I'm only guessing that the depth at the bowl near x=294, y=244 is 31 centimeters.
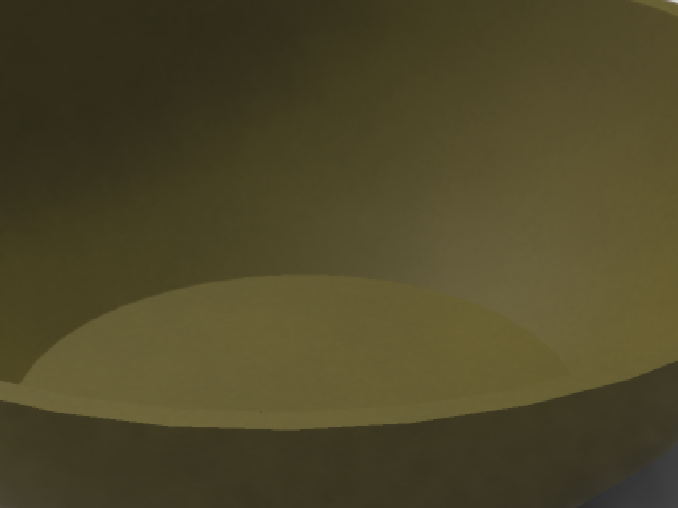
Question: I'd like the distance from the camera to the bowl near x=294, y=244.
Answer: 32.8 centimeters

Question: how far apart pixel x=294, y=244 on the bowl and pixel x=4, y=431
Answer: 9.4 centimeters

